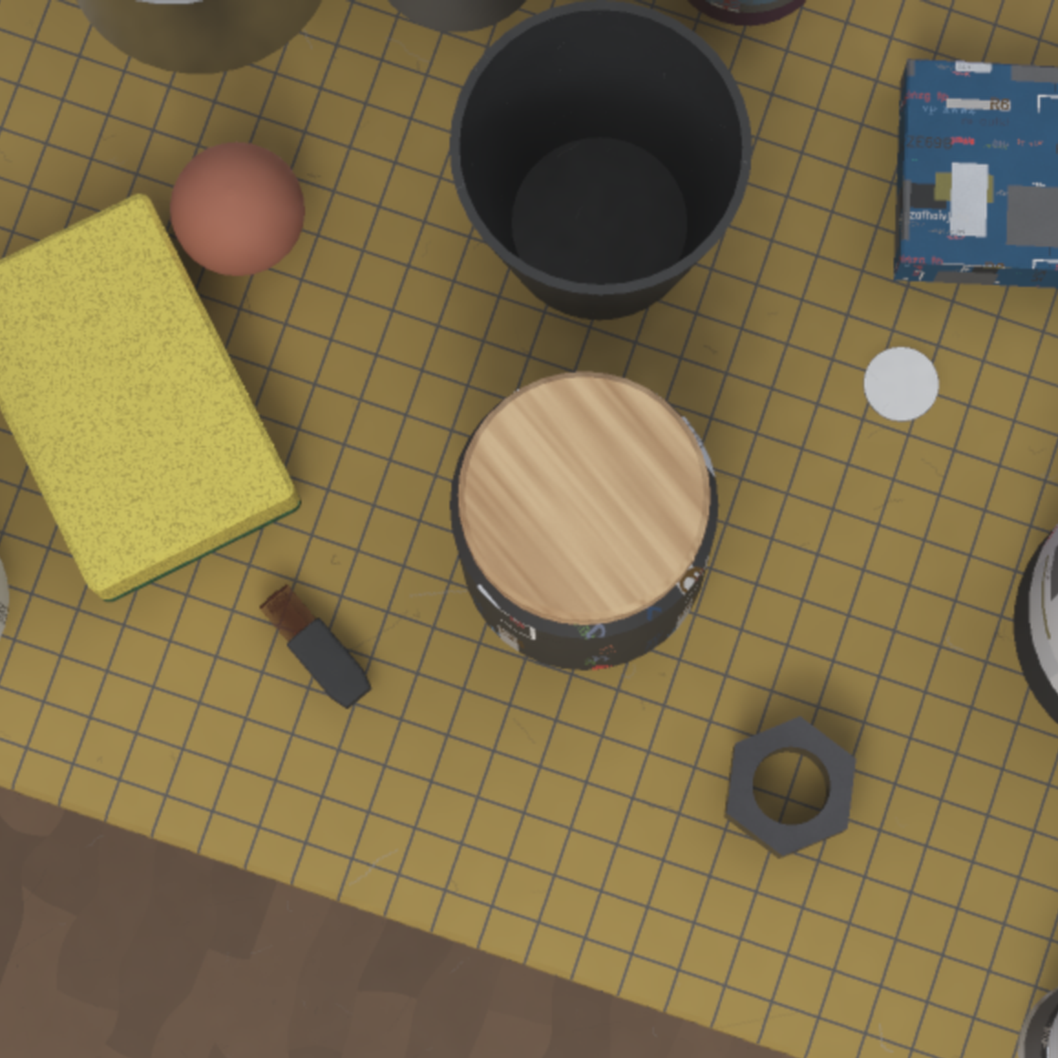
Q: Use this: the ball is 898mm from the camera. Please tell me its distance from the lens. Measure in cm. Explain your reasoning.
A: Depth = 89.8 cm (given)
So the depth is 89.8 cm.
